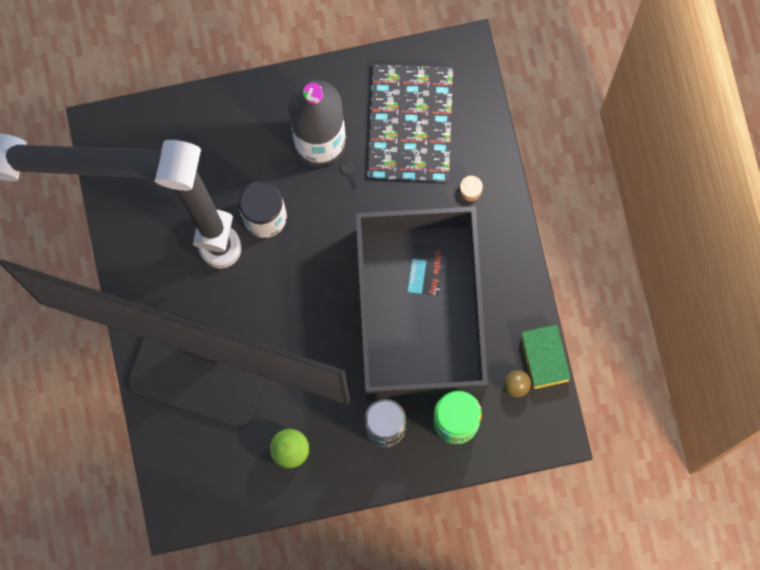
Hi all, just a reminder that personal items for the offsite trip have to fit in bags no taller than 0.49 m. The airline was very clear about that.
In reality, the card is 0.05 m wide.
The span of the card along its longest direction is 0.08 m.
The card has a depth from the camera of 3.29 m.
